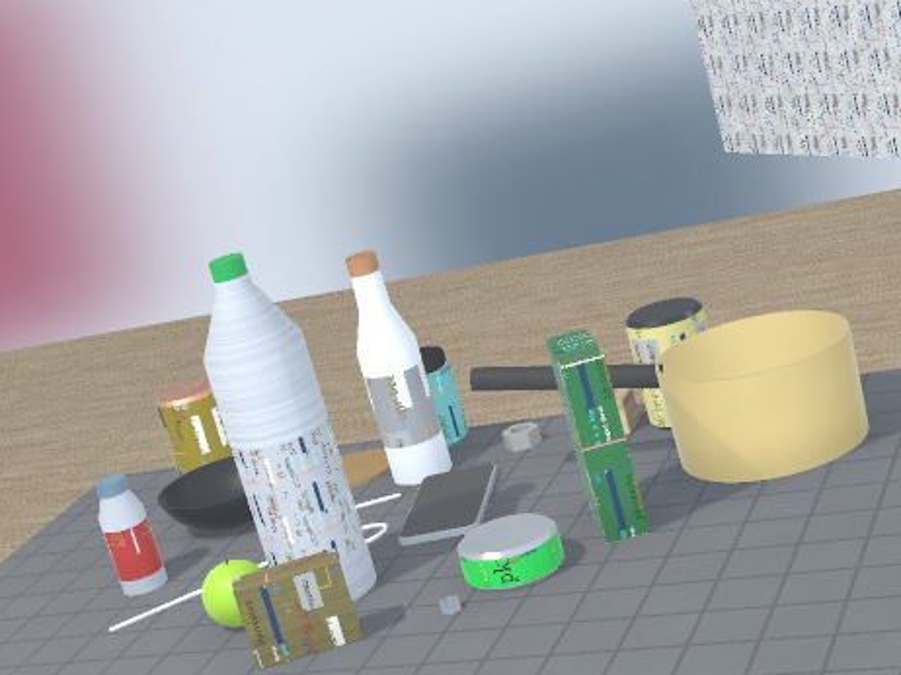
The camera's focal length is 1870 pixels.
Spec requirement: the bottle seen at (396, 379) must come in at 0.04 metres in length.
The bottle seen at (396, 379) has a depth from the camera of 1.82 metres.
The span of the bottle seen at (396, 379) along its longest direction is 0.23 metres.
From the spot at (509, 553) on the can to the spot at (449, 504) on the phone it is 0.22 metres.
